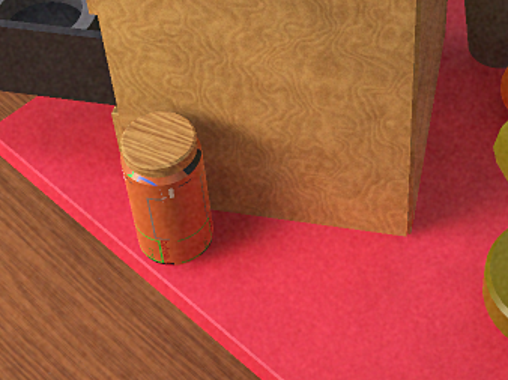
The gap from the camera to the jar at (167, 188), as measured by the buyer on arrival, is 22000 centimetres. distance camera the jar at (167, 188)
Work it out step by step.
22000 centimetres can't be right, so I'll go by the picture.
True size ≈ 6.3 cm
Edge pixels: (129, 196), (205, 180)
Size in pixels = √((205 - 129)² + (196 - 180)²) = 78 px
Focal length ≈ 1230 px
Distance from the camera = focal length · true size / size in pixels = 1230 · 6.3 / 78 = 99.3 cm
